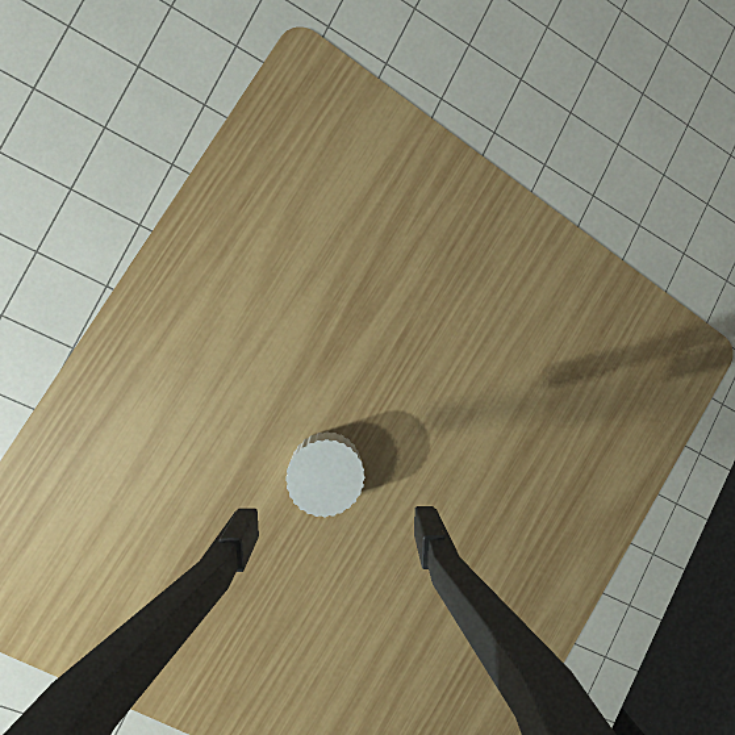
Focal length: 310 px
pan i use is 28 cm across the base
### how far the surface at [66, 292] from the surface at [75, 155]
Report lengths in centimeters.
Straight line: 8.7 cm.

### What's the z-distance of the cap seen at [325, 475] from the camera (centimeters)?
The depth is 20.1 cm.

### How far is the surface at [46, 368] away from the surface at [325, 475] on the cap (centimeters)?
I'd say 19.1 cm.

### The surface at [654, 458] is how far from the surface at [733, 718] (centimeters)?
Looks like 229.2 cm.

